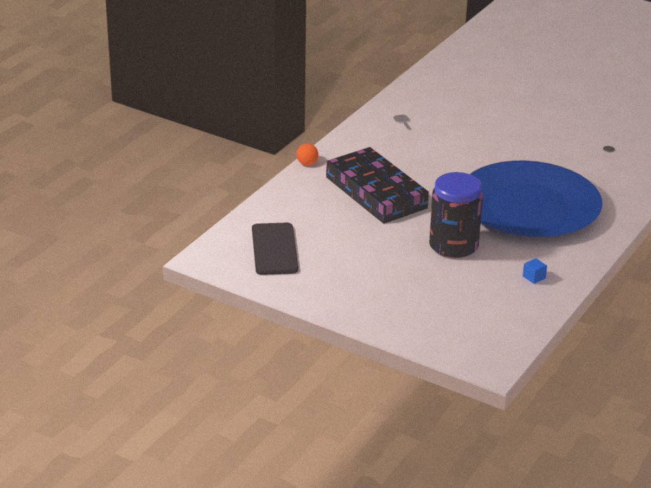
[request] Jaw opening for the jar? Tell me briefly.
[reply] Around 0.3 feet across.
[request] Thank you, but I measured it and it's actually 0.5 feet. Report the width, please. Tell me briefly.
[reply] According to the information above, 0.5 feet.
